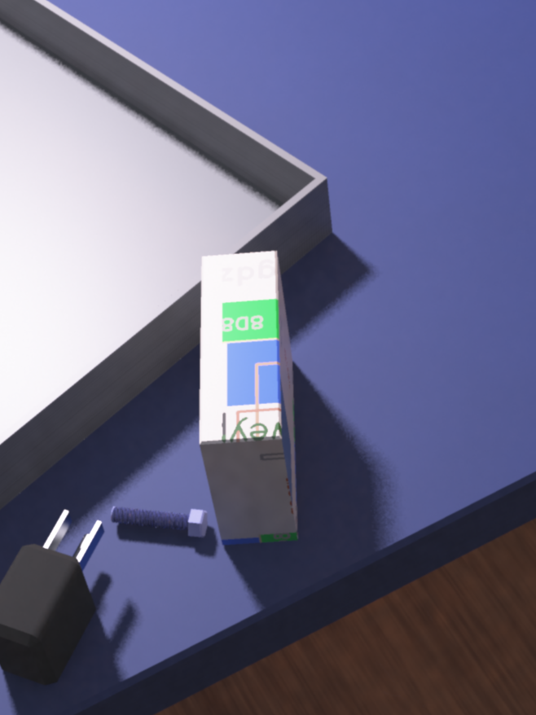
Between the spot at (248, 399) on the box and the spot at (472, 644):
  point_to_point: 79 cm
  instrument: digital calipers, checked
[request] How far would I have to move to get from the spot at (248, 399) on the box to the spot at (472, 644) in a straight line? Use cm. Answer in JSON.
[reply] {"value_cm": 79}
